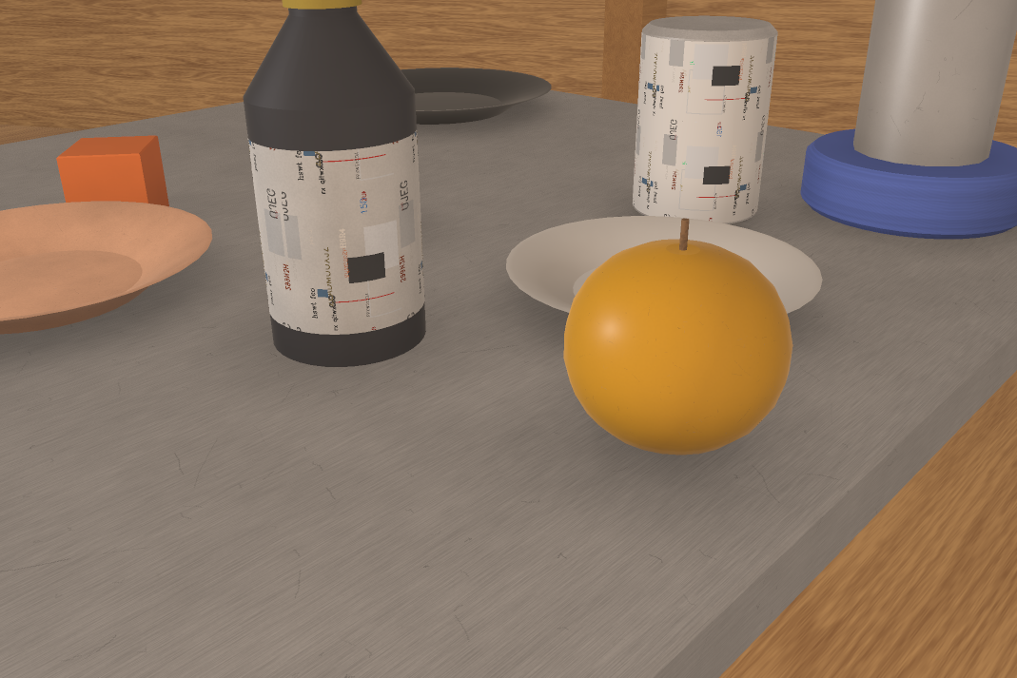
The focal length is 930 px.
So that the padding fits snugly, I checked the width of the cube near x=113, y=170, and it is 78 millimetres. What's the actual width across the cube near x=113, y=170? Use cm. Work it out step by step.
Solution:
Real span ≈ 7.8 cm (your figure)
No estimate is needed, so the answer is 7.8 cm.
